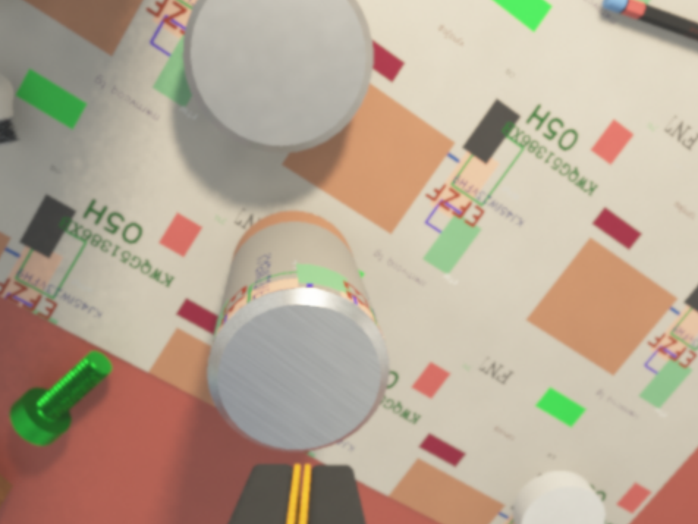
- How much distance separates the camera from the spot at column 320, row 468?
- 5.3 in.
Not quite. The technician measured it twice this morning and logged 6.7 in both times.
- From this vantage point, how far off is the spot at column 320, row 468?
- 6.7 in.
